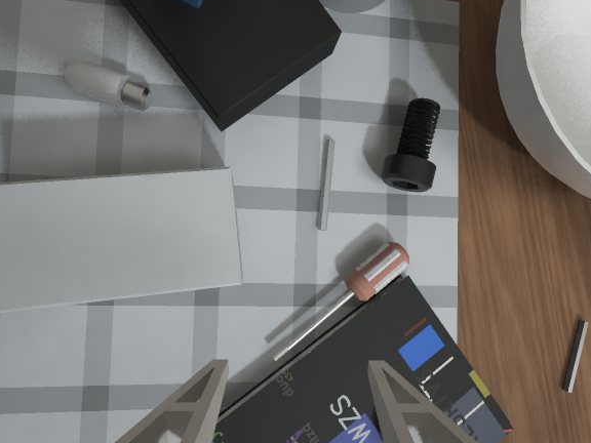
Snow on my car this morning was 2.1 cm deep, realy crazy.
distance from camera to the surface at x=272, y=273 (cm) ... 22.9
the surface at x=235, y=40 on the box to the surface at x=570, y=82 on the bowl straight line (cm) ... 23.1
